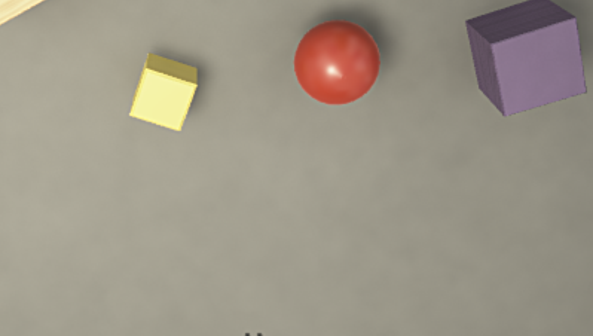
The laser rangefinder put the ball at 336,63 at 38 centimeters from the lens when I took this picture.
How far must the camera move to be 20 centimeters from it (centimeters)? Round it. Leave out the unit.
18
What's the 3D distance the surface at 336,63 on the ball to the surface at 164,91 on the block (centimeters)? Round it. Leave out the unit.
9
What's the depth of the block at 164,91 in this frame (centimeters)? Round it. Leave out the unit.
39
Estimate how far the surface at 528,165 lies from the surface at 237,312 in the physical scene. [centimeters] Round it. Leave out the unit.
19
